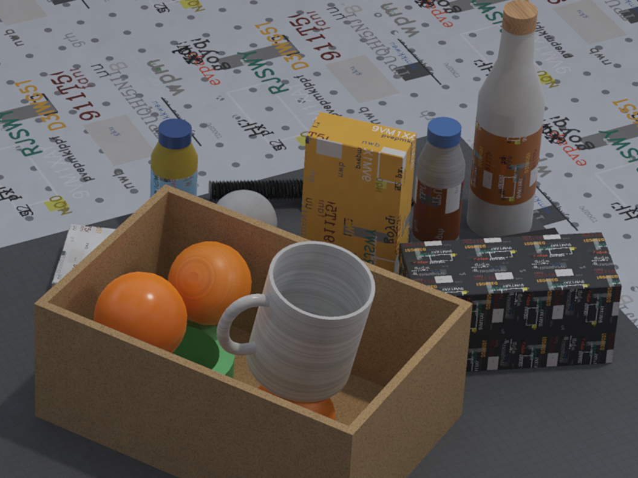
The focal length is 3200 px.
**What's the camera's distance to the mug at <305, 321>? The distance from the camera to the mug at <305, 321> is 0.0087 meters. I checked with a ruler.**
About 2.54 meters, going by the photo. Is 0.0087 meters a typo?

